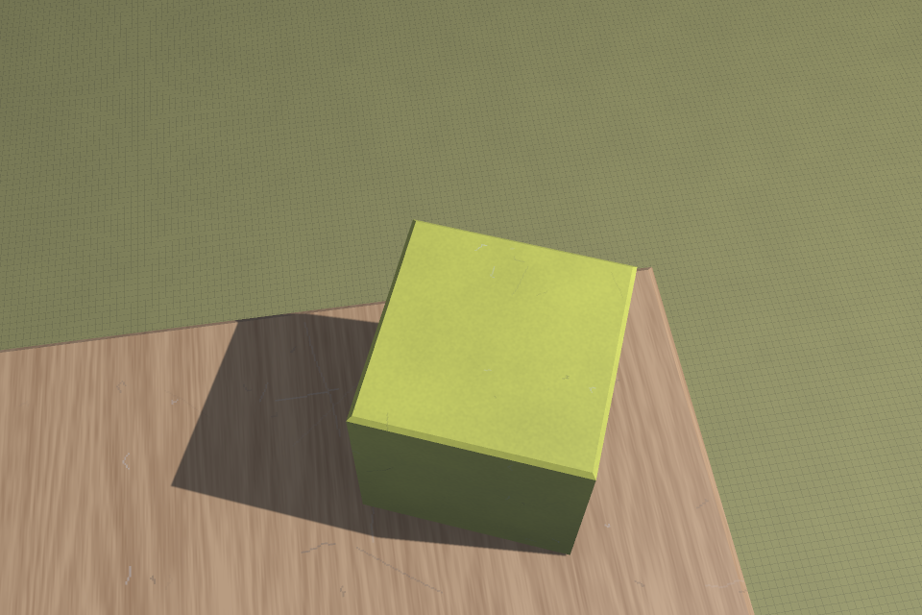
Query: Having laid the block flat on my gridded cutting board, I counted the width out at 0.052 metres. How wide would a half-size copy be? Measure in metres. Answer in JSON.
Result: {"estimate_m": 0.026}
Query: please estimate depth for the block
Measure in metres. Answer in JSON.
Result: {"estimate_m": 0.217}
